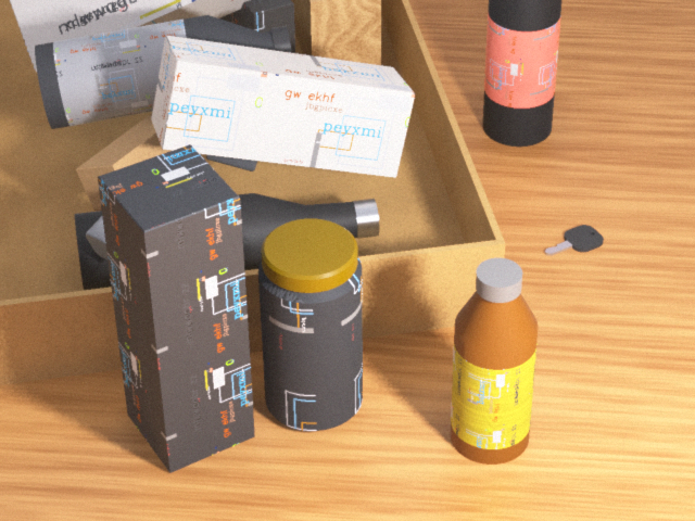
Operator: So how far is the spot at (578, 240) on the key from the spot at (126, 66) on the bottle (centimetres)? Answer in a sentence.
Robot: The Euclidean distance from the spot at (578, 240) on the key to the spot at (126, 66) on the bottle measures 38.4 cm.
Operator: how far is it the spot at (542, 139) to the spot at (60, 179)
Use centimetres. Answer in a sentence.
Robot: Between the spot at (542, 139) and the spot at (60, 179), the distance is 41 cm.
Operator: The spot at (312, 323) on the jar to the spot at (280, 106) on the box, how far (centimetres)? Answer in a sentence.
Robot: A straight line from the spot at (312, 323) on the jar to the spot at (280, 106) on the box would be 22.6 cm long.
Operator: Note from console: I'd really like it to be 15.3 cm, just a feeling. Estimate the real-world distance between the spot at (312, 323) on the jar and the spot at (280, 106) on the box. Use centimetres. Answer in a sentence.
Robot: From the spot at (312, 323) on the jar to the spot at (280, 106) on the box it is 22.6 cm.
